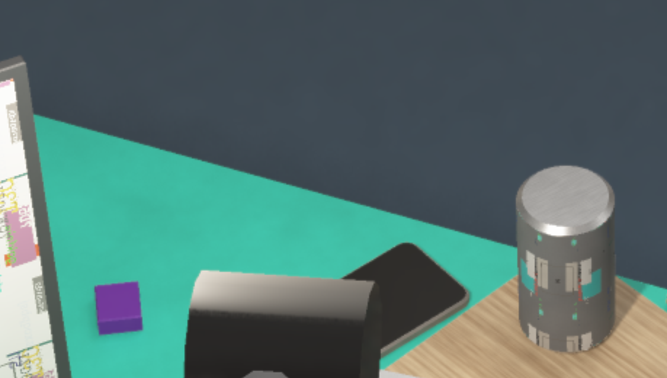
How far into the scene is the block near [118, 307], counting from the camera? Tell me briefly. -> Around 273 cm.
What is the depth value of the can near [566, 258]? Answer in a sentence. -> Its depth is about 263 cm.
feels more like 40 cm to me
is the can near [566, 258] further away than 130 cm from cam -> Yes
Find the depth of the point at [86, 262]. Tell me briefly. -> 278 cm from the camera.
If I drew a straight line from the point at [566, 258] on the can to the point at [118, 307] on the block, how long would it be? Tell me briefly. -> Approximately 32 cm.
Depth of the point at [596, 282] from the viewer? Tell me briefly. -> About 265 cm.
